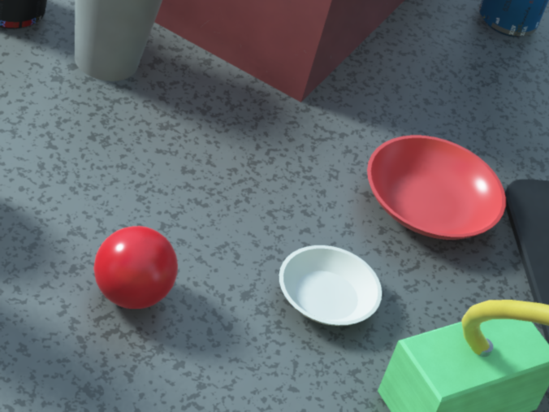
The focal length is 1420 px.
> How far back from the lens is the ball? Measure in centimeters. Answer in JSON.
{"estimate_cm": 94.8}
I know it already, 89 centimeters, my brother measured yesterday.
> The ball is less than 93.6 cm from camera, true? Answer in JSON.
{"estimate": true}
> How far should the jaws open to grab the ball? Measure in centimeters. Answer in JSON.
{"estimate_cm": 5.1}
